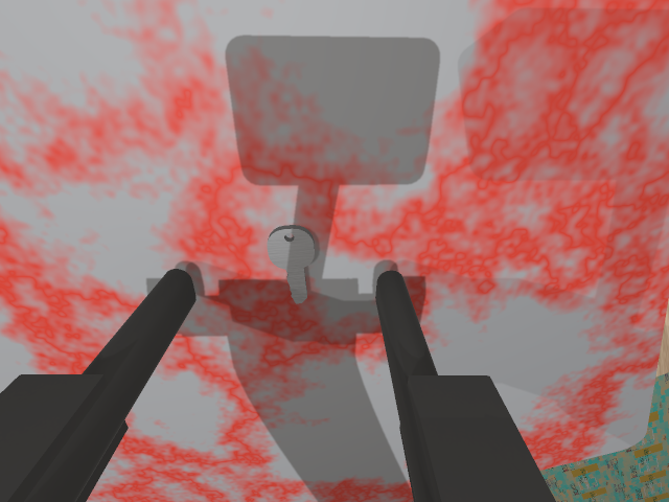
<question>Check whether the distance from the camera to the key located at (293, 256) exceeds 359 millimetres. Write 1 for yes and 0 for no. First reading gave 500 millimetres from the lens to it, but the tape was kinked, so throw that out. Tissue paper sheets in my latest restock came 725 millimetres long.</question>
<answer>0</answer>
